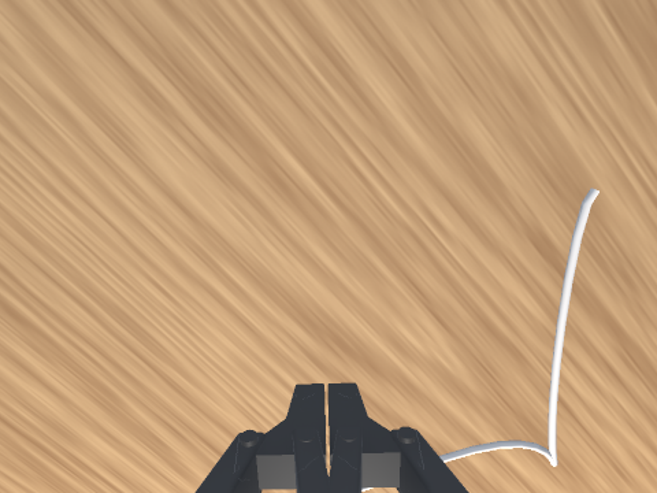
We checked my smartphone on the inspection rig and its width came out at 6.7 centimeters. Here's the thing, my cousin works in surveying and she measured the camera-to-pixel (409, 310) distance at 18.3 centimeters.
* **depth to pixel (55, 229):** 17 centimeters
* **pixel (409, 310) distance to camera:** 18.3 centimeters
